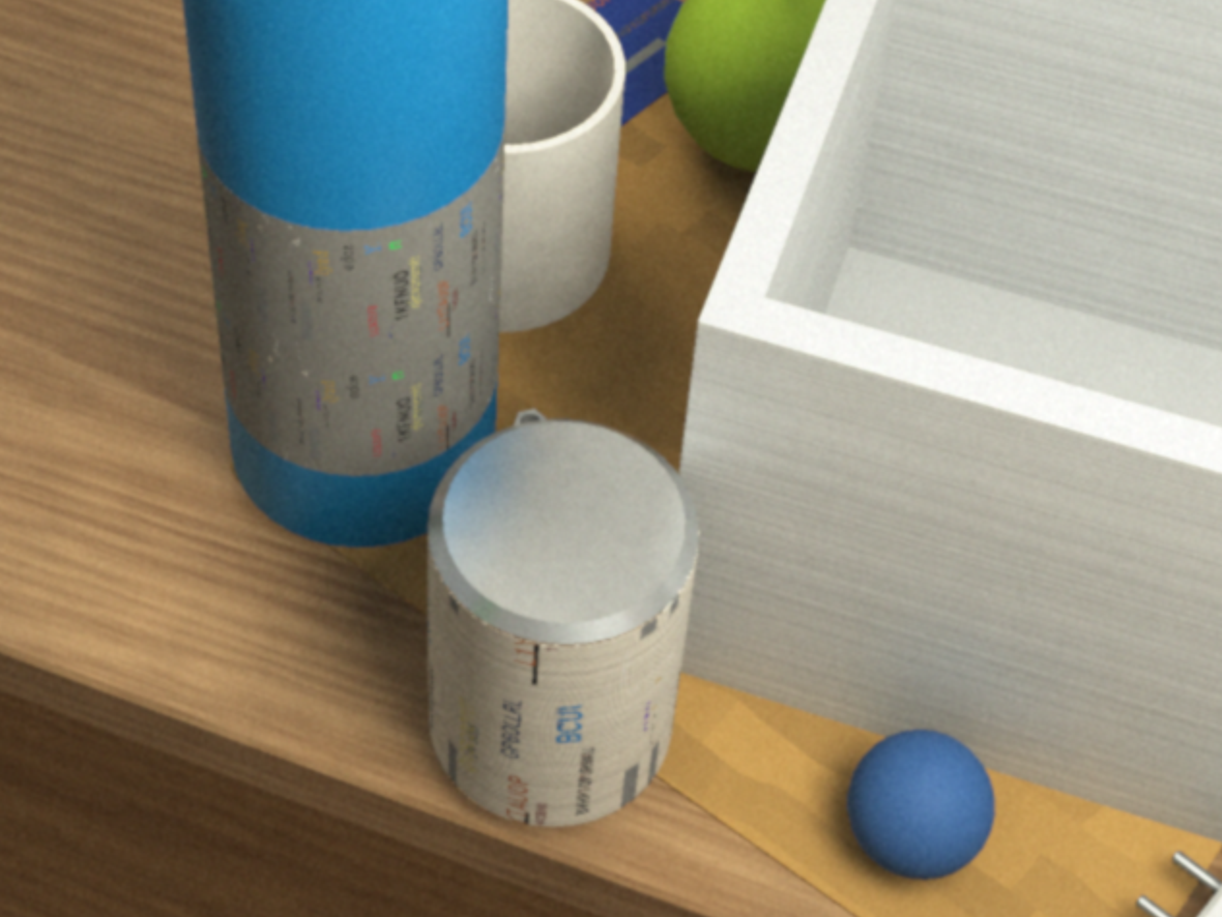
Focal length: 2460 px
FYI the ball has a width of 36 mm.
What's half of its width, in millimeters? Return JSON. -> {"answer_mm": 18}
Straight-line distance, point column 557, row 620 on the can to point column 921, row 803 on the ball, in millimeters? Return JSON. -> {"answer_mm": 111}
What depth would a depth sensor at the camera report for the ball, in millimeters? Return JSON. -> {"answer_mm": 605}
